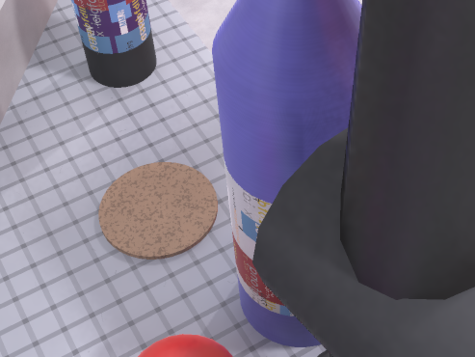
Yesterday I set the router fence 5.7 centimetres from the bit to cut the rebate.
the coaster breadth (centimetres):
9
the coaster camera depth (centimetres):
65.7
